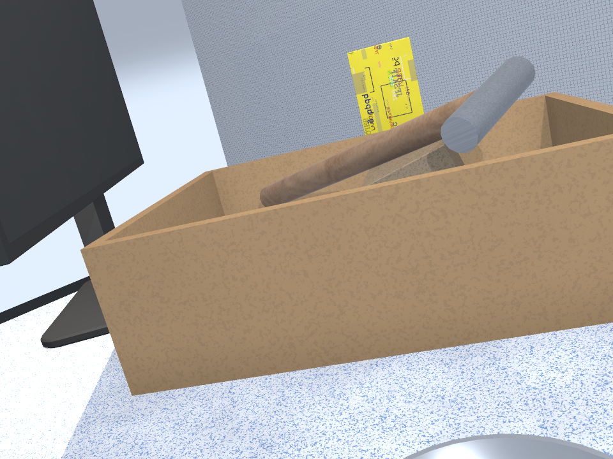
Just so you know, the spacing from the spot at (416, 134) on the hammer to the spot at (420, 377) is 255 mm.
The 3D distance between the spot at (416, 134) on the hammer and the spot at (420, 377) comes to 255 mm.
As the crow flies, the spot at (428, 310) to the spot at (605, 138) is 201 mm.
